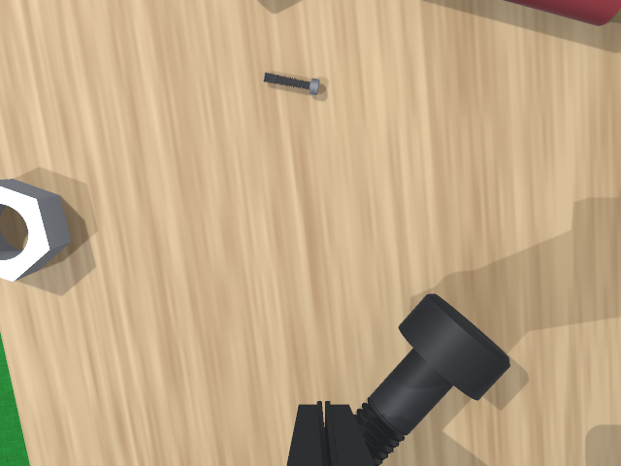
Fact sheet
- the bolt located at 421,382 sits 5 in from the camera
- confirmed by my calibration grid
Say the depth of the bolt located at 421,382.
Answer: 5 in
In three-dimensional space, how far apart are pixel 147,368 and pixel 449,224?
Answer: 4 in
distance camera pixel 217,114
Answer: 5 in
